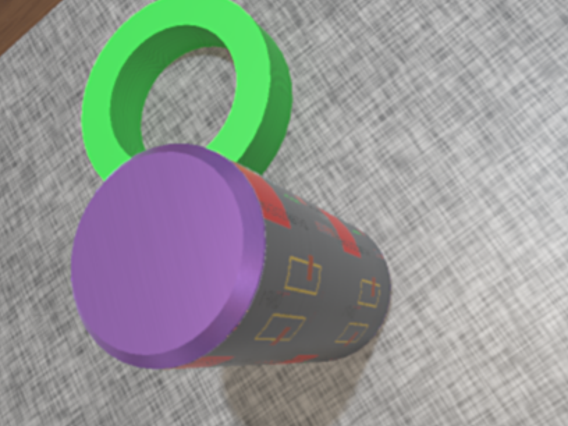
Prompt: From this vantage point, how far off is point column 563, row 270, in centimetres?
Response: 23.3 cm

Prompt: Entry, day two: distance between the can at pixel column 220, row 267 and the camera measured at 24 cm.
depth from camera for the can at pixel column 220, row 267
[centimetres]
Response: 24 cm

